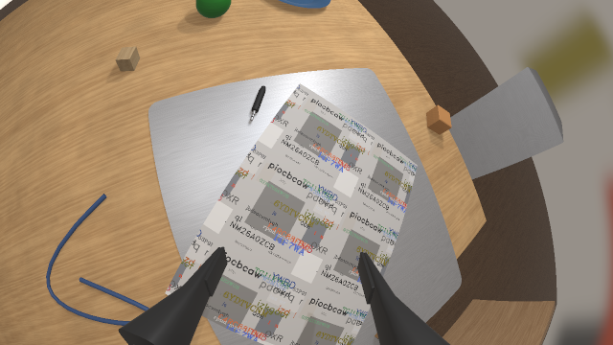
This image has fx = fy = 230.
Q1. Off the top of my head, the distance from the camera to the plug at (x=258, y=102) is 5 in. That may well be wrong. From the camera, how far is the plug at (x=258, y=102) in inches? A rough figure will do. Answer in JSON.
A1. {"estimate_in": 10}

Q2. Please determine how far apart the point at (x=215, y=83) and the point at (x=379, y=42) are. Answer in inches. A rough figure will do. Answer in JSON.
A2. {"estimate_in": 13}

